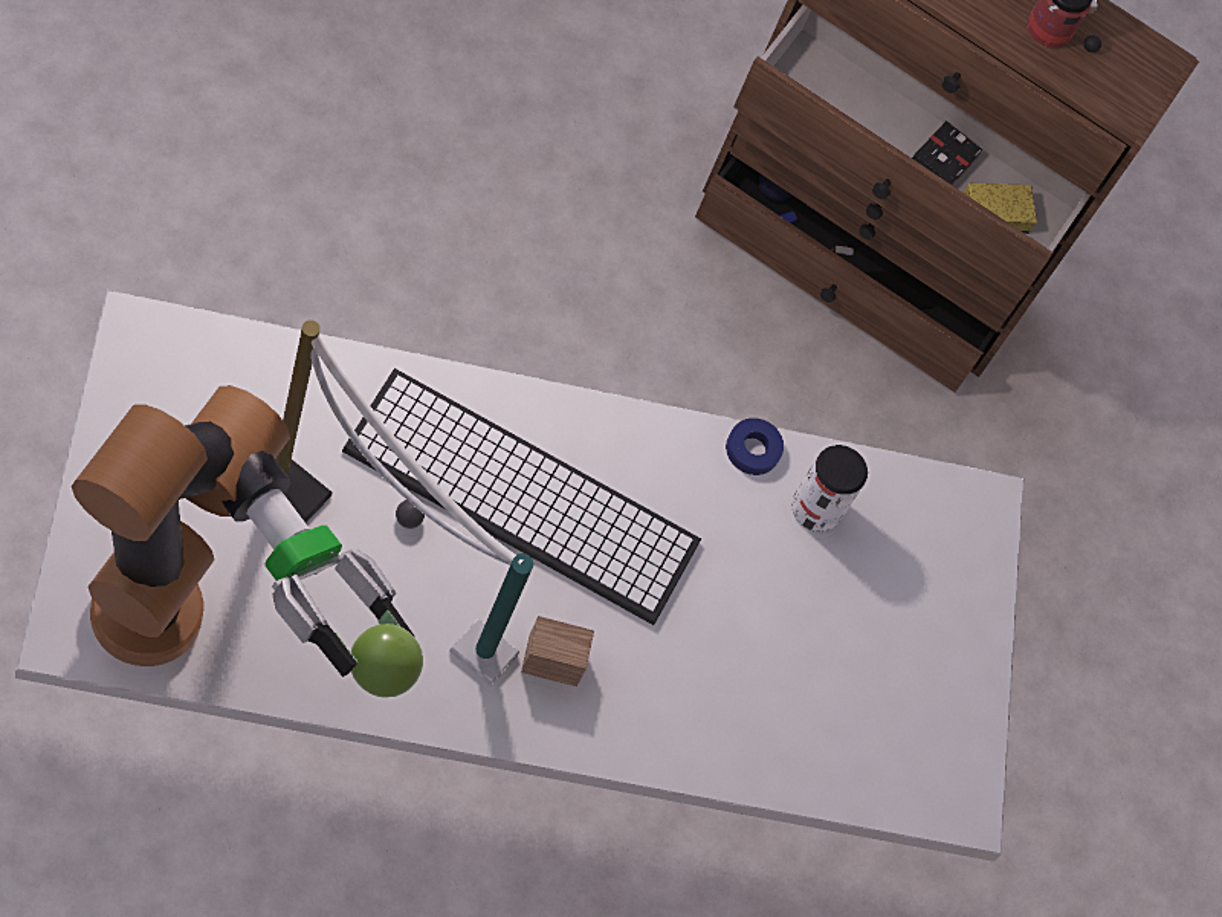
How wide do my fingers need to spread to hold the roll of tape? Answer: 0.07 m.
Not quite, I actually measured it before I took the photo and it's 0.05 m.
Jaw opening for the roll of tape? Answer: 0.05 m.
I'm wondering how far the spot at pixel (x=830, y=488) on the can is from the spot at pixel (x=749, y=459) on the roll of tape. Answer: 0.11 m.
